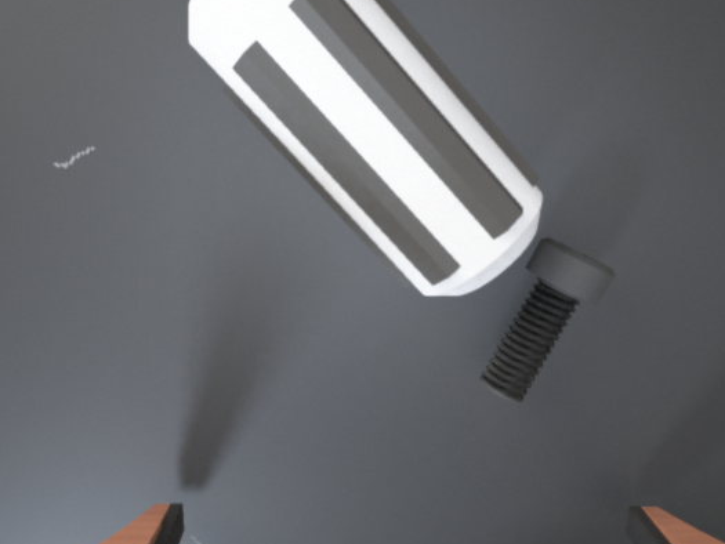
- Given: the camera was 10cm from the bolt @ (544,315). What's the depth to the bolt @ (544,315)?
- From what you told me, 10cm.
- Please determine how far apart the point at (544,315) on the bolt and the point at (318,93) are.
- I get 4.8cm.
